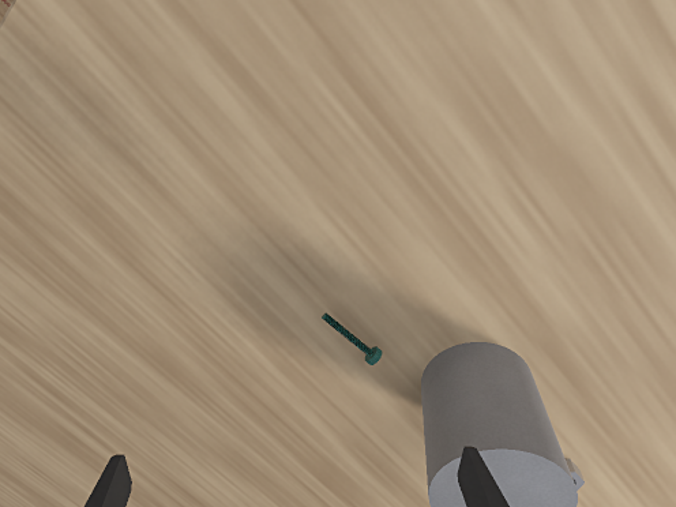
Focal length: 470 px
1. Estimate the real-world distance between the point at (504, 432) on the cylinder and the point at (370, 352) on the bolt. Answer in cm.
5.7 centimetres.
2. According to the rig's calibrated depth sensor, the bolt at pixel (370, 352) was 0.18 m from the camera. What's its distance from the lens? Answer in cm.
18 centimetres.
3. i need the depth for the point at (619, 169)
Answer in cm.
14.7 centimetres.
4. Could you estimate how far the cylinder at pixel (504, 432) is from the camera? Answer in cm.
13.7 centimetres.
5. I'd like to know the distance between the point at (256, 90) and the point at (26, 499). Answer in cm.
27.5 centimetres.
